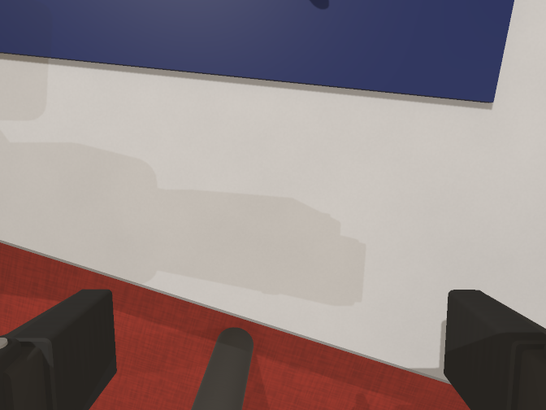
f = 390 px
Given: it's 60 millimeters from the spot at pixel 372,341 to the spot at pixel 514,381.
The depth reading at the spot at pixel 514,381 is 65 millimeters.
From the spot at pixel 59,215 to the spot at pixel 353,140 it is 93 millimeters.
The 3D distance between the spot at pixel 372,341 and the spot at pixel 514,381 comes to 60 millimeters.
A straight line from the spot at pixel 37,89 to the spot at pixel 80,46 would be 19 millimeters long.
